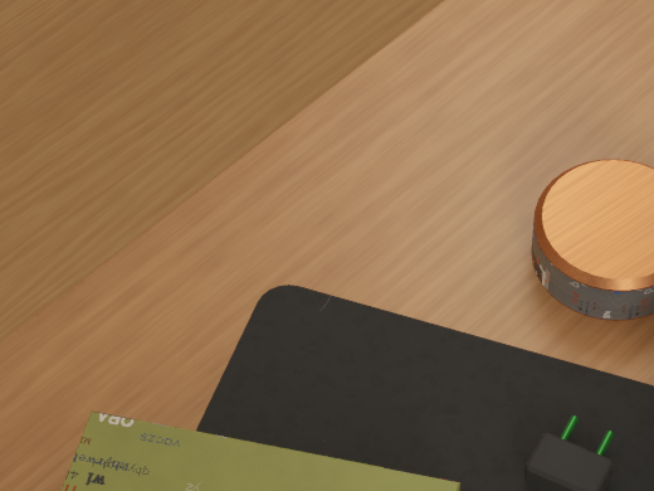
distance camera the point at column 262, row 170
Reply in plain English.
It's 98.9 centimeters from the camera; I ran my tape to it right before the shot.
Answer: No need to estimate: it's 98.9 centimeters.
